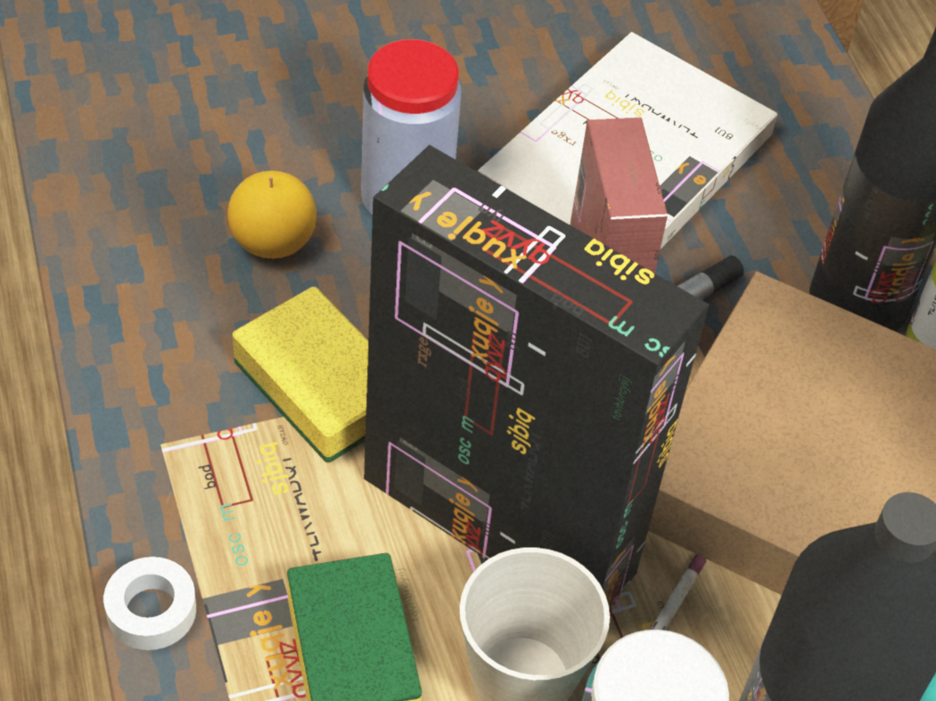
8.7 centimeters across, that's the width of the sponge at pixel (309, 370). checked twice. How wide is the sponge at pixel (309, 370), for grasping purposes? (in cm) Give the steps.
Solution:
Real size ≈ 8.7 cm (as stated)
So the width is 8.7 cm.
